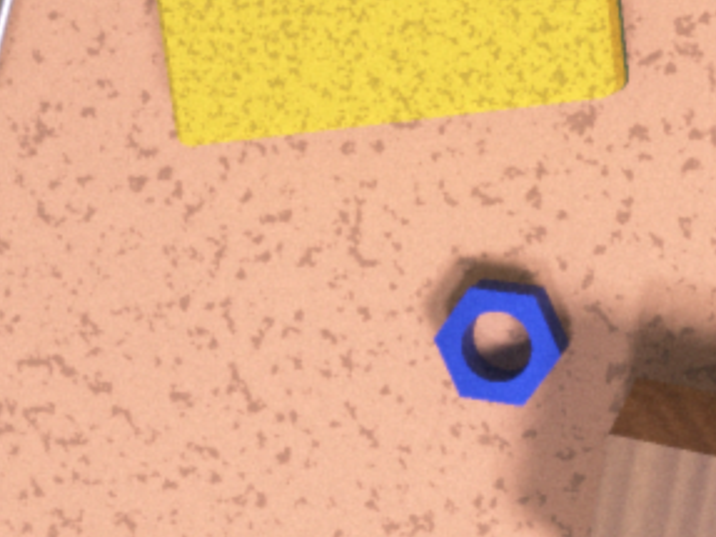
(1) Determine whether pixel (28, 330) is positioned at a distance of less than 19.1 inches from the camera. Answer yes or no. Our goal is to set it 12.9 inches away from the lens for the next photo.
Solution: Yes
